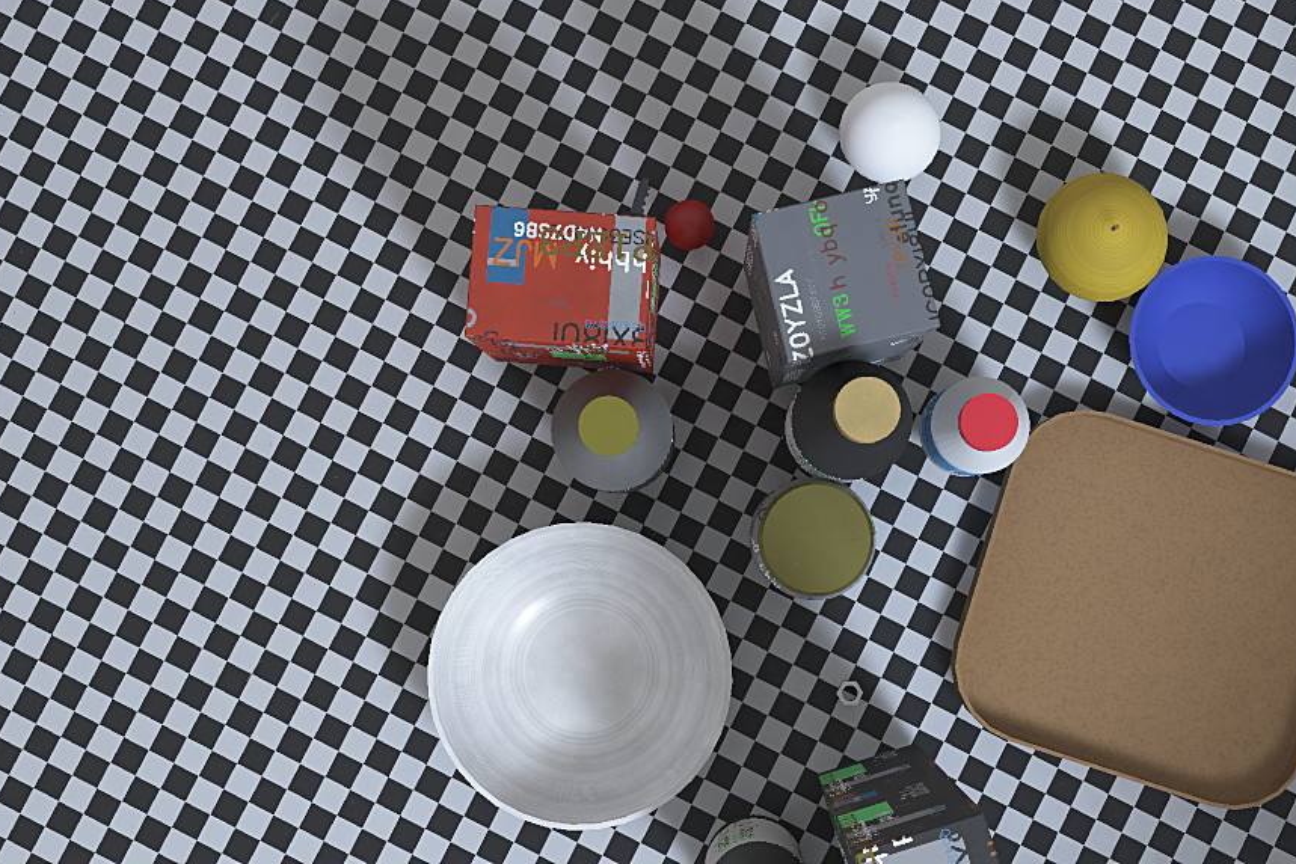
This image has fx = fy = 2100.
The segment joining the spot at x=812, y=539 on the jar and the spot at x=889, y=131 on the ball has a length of 233 millimetres.
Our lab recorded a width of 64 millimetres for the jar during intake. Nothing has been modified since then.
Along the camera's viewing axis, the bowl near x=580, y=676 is 1174 millimetres out.
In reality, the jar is 64 millimetres wide.
